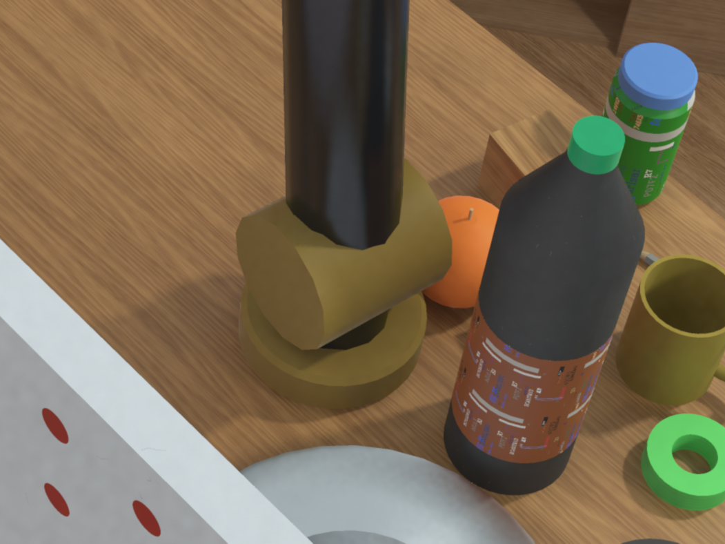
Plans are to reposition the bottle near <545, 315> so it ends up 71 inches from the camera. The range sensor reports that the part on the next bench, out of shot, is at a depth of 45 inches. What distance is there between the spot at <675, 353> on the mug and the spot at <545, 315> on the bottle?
8 inches.

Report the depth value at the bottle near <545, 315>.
46 inches.

